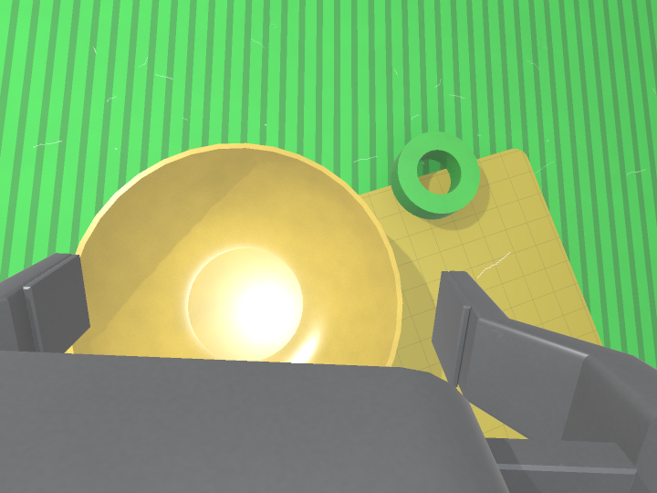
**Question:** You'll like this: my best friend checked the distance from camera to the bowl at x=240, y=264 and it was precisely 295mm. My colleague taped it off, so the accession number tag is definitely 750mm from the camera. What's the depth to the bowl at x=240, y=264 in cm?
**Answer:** 29.5 cm.

